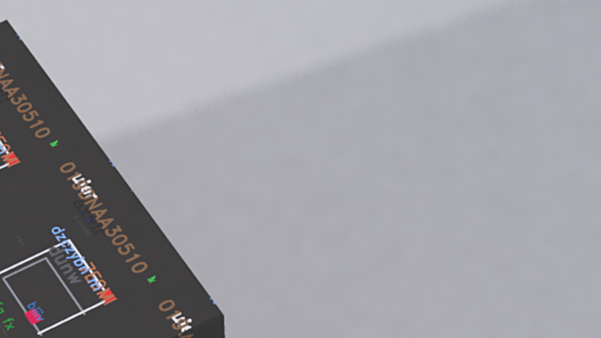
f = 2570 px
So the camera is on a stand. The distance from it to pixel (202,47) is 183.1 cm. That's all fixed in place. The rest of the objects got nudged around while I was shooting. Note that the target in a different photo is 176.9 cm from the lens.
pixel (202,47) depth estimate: 183.1 cm
